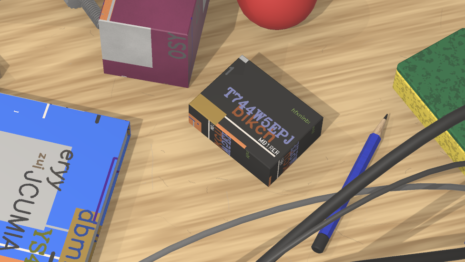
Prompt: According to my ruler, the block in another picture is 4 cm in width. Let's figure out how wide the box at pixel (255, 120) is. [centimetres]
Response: 8.7 cm

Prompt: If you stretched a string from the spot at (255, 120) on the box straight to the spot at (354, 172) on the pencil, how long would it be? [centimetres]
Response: 8.5 cm

